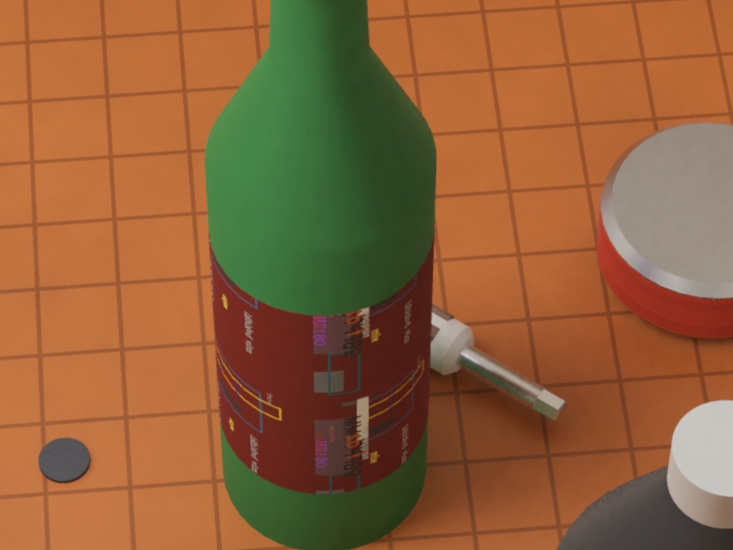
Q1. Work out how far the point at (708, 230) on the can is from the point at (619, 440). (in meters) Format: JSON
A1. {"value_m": 0.09}

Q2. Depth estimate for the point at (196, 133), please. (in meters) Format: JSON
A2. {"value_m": 1.32}

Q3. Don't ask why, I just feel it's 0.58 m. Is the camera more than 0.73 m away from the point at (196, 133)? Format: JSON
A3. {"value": true}

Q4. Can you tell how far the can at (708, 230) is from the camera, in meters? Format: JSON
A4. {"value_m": 1.24}

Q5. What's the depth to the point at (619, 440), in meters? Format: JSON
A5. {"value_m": 1.23}

